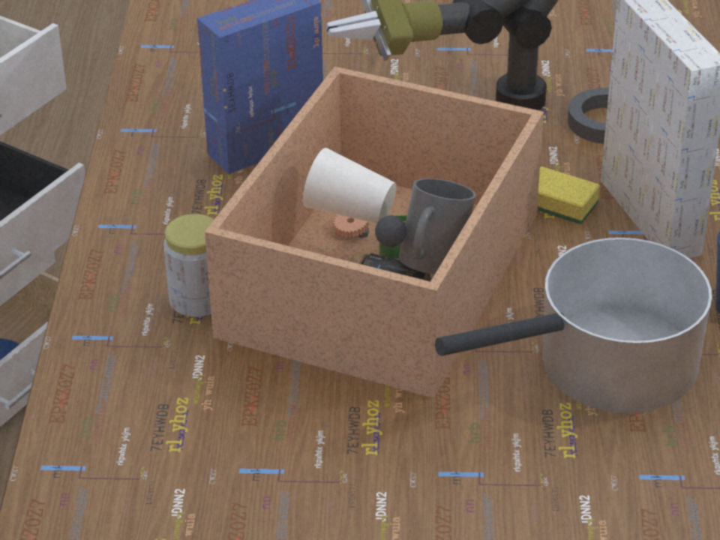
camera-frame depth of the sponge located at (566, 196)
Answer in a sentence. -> The z-distance from the camera to the sponge located at (566, 196) is 2.47 meters.
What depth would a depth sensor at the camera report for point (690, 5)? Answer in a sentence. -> The z-distance from the camera to point (690, 5) is 2.93 meters.
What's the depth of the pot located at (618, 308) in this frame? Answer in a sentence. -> The camera is separated from the pot located at (618, 308) by 2.33 meters.
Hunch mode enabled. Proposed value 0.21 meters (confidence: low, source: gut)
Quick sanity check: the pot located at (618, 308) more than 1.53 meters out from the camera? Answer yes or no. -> Yes
